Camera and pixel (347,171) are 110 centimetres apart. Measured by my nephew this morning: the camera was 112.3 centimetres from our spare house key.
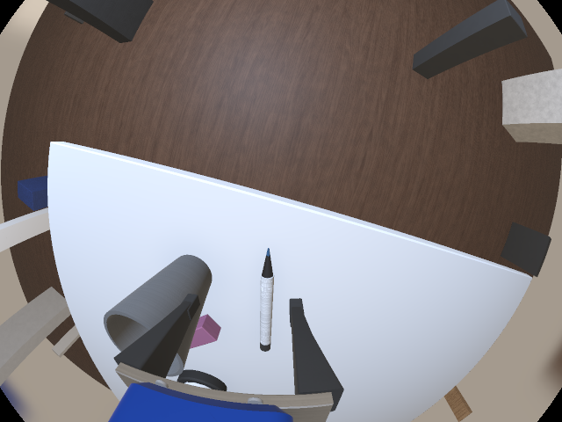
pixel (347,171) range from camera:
110 centimetres.
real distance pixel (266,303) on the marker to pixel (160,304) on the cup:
11.7 centimetres.
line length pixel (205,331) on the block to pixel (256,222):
14.5 centimetres.
